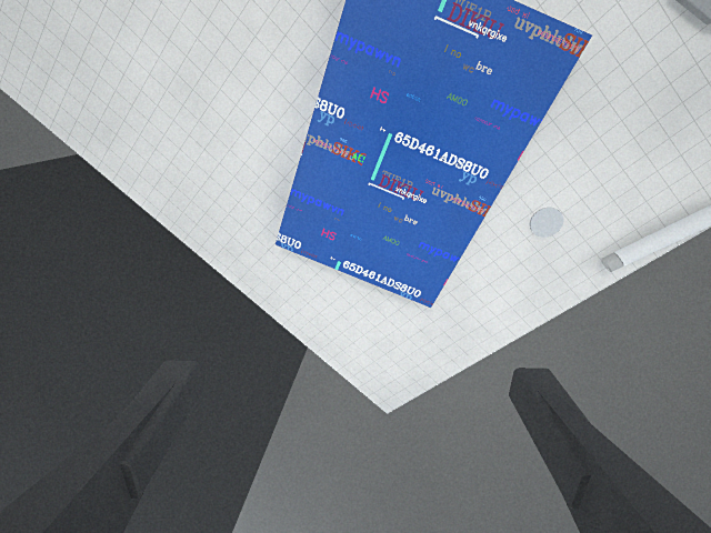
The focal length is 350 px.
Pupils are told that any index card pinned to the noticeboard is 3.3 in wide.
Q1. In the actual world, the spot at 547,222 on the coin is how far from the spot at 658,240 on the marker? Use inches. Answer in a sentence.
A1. From the spot at 547,222 on the coin to the spot at 658,240 on the marker it is 3 in.

